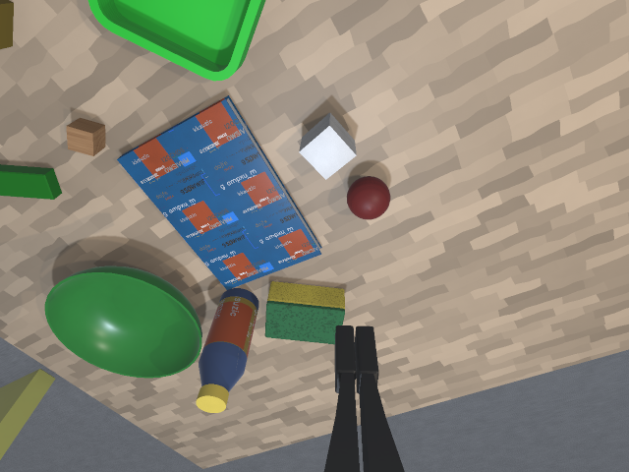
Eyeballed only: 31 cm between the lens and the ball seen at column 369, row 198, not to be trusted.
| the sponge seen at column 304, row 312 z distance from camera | 45 cm. |
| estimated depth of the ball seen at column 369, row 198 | 36 cm. |
